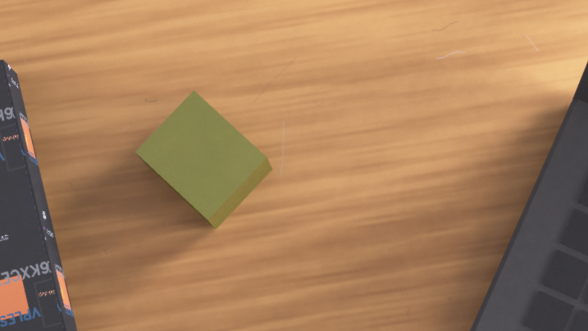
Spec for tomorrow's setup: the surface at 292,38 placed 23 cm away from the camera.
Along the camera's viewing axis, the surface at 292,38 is 85.1 cm out.
